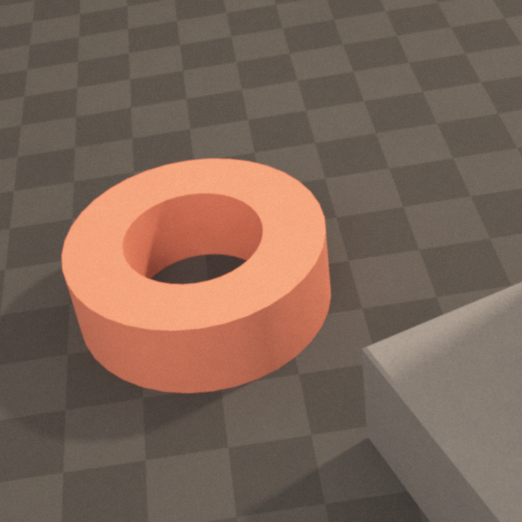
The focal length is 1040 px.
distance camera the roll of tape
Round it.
About 21 cm.
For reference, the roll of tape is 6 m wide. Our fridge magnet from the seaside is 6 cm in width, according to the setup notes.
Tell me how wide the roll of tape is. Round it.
Roughly 6 cm. The 6 m figure must have the wrong number or unit.
